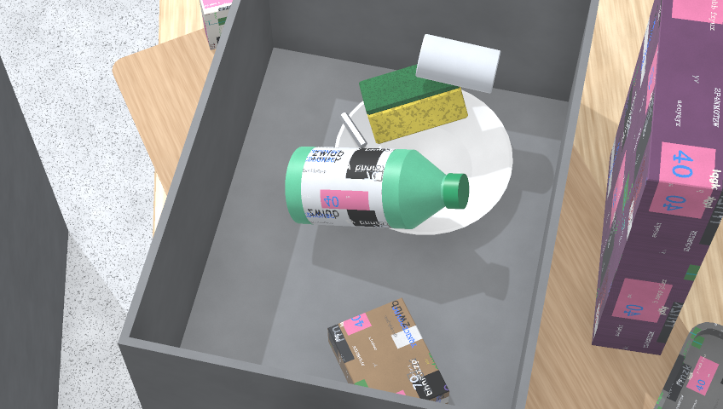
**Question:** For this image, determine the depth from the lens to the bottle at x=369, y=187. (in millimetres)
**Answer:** It's roughly 1202mm from the lens.

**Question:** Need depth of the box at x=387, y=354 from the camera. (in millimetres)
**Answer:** The camera is 1202mm from the box at x=387, y=354.

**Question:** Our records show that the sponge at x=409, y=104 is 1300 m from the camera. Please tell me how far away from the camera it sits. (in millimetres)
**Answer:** It looks closer to 1268mm, so I'd double-check that 1300 m.

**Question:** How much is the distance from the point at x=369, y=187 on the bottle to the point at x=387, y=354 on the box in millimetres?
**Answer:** roughly 139mm

